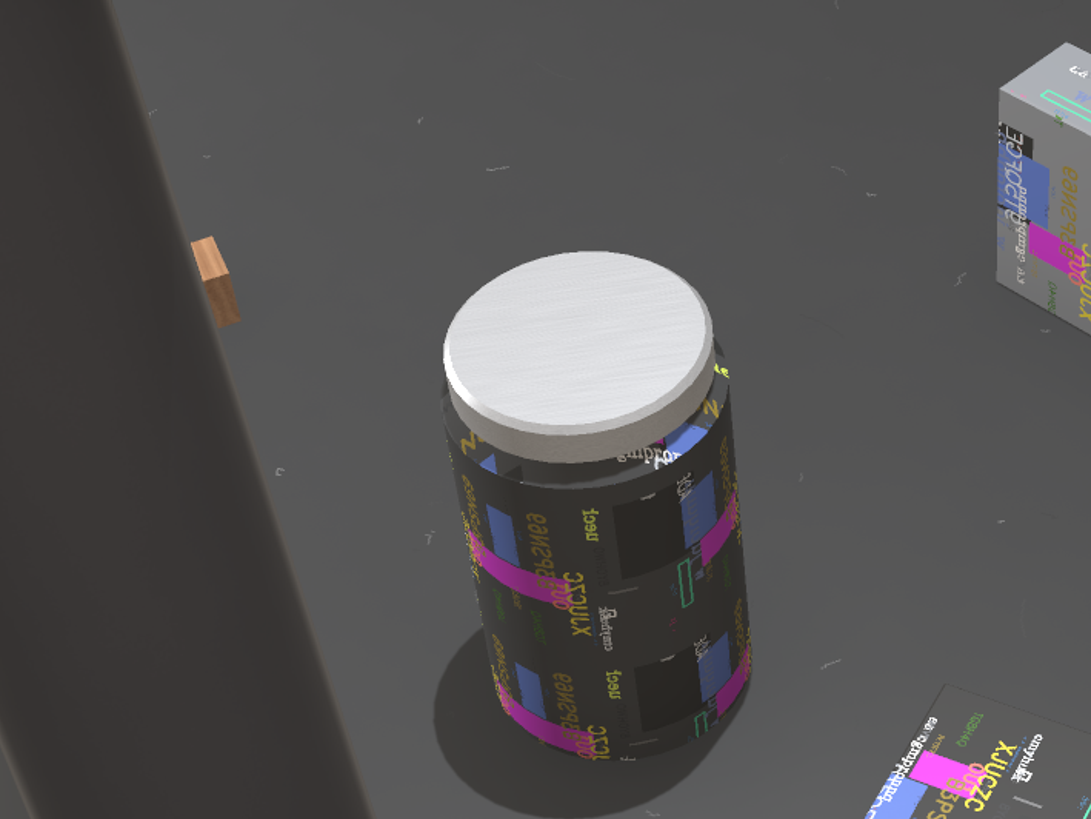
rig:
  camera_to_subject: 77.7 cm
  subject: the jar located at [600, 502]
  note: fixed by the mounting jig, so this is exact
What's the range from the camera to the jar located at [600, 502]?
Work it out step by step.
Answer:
Distance = 77.7 cm (given)
Answer: 77.7 cm
